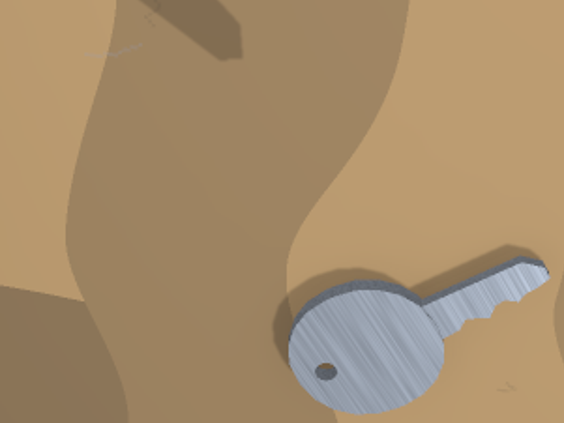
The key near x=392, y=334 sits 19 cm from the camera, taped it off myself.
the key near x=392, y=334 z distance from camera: 19 cm
